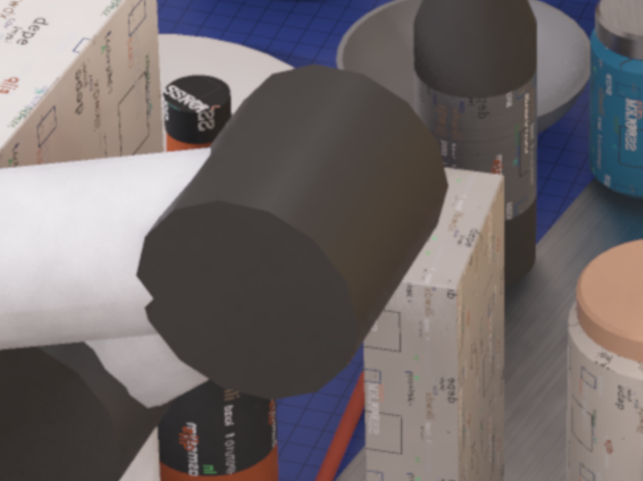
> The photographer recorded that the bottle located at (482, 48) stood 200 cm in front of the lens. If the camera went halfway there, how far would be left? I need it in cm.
100 cm
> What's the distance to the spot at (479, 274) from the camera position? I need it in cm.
185 cm
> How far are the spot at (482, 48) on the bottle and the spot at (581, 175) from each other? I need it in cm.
16 cm
